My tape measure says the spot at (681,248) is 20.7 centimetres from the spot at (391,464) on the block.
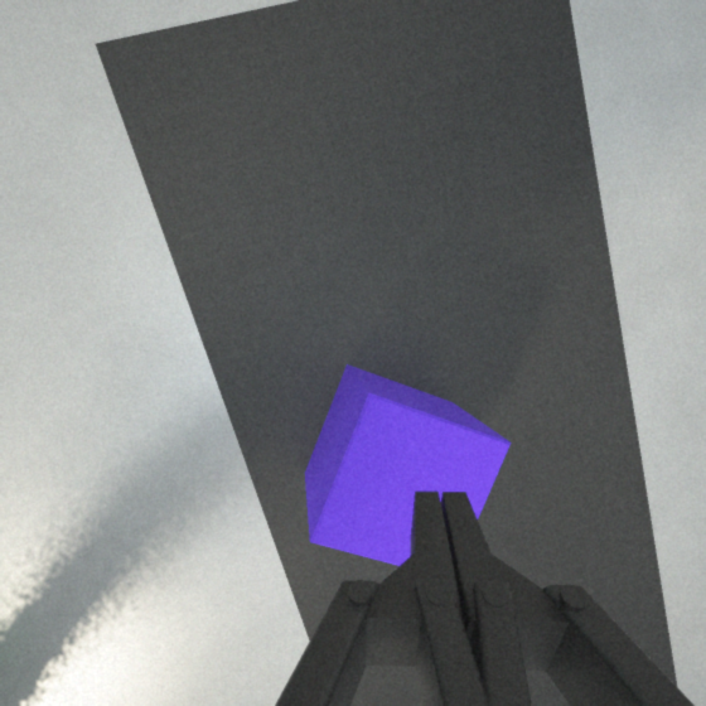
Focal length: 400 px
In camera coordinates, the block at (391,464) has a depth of 14.9 centimetres.
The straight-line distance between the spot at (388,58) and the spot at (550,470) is 22.7 centimetres.
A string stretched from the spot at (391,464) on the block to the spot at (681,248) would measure 20.7 centimetres.
